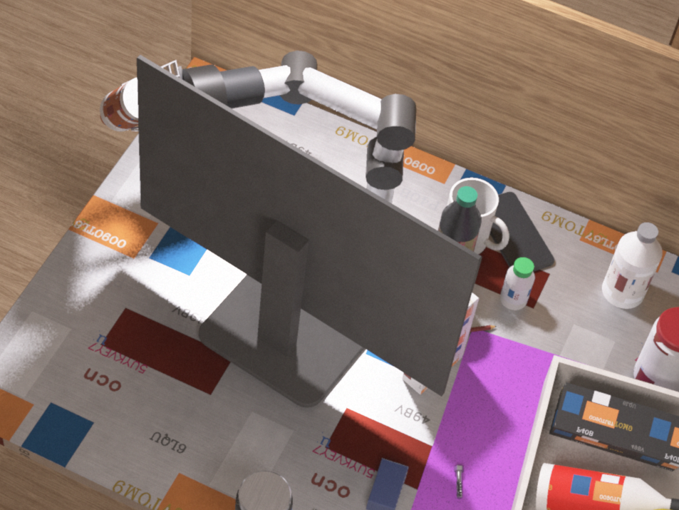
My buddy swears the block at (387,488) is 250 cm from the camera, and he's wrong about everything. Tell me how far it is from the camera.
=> Around 221 cm.
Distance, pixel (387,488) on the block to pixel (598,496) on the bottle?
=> Estimated: 29 cm.
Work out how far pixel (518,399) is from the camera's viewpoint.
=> Pixel (518,399) sits about 234 cm away.
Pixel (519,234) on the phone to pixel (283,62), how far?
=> About 47 cm apart.
